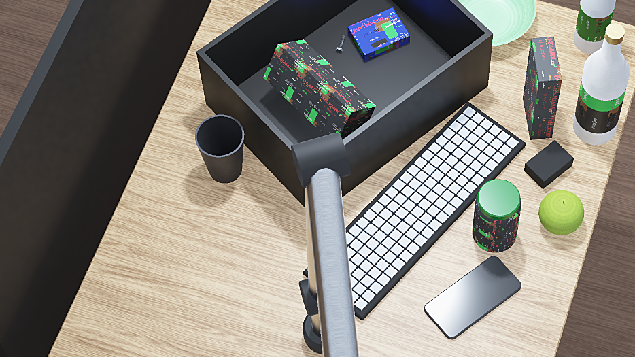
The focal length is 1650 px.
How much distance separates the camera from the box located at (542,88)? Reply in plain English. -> 2.73 m.
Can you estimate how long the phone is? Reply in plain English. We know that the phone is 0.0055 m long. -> I think there's been a mix-up: it looks like 0.16 m, not 0.0055 m.
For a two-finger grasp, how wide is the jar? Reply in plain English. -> roughly 0.07 m
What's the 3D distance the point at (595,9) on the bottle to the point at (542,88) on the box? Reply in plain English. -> roughly 0.21 m
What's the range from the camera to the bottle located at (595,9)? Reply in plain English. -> It's 2.84 m away.
